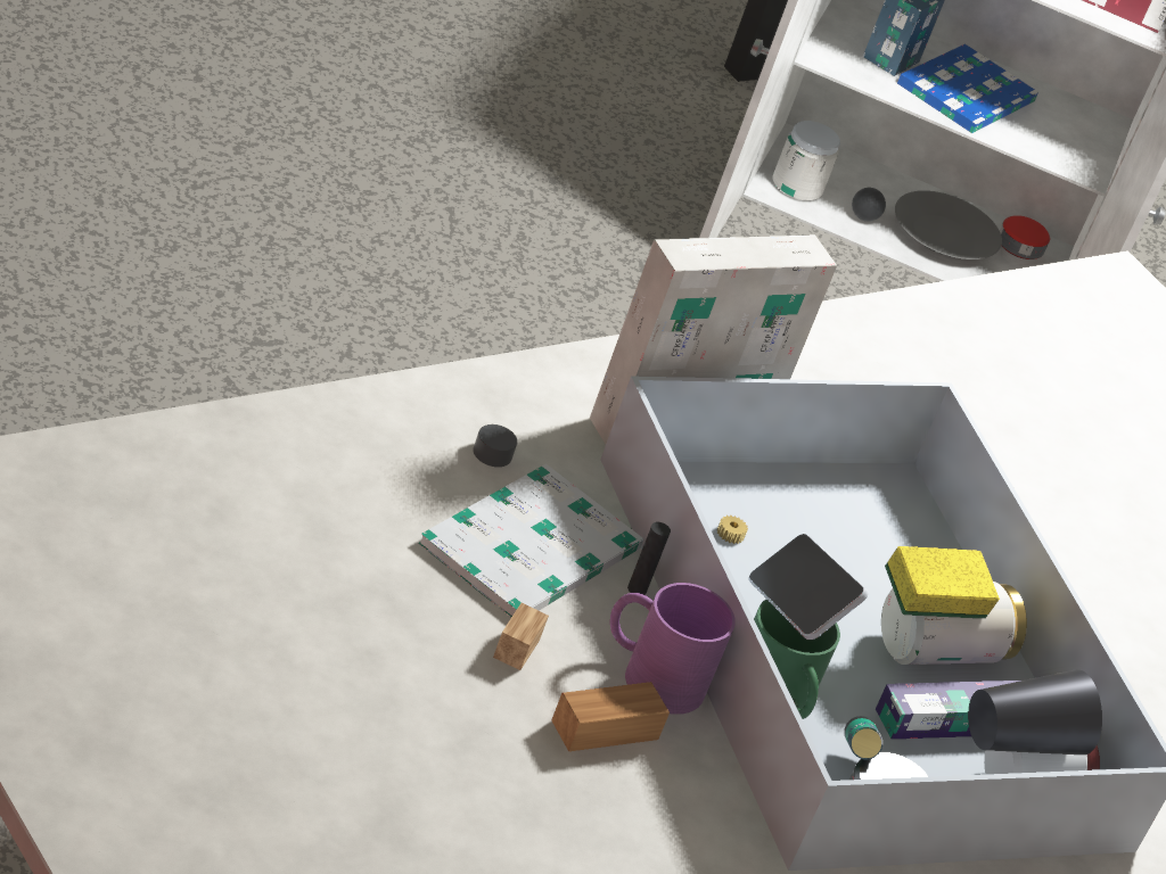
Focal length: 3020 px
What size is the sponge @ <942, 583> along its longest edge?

11 centimeters.

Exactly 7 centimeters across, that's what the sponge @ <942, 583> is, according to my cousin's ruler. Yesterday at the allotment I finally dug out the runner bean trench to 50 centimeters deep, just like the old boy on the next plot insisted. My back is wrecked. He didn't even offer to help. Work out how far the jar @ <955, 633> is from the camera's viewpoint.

304 centimeters.

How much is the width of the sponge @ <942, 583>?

7 centimeters.

